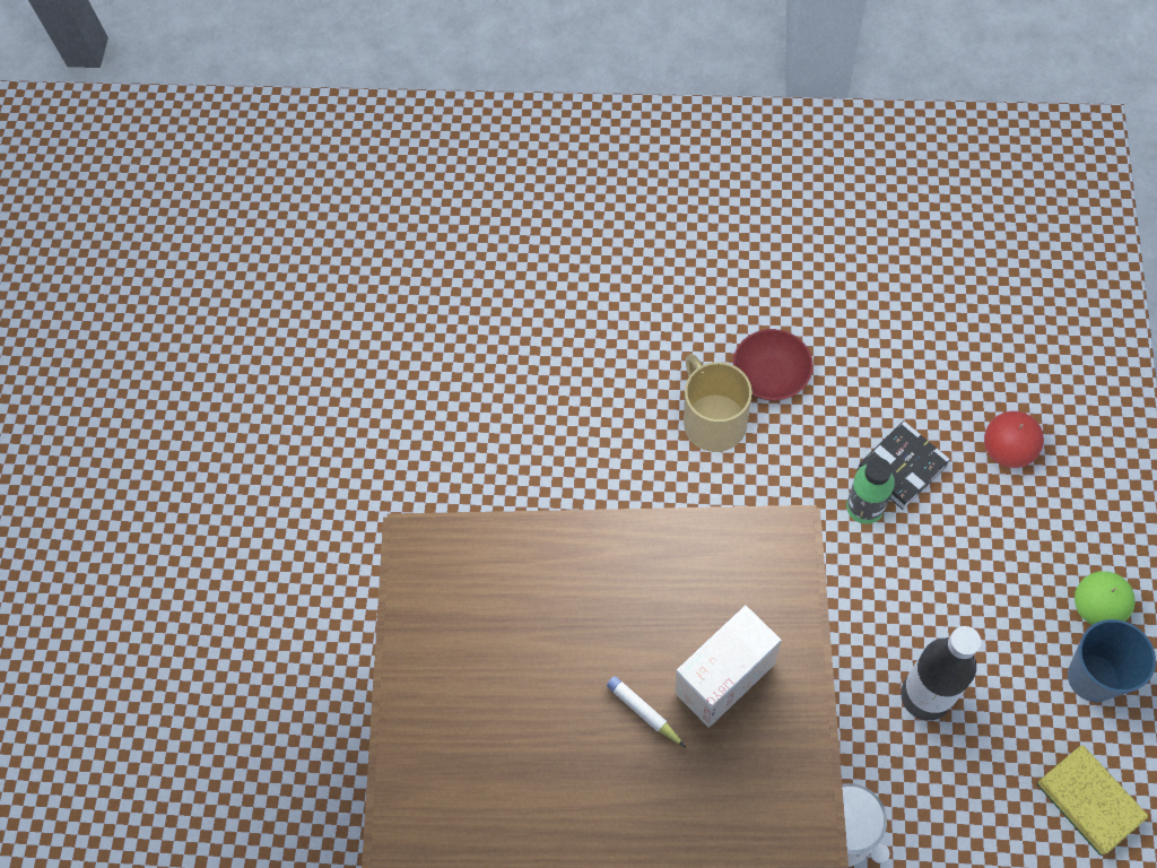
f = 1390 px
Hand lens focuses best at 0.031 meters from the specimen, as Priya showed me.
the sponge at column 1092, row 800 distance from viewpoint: 1.6 meters
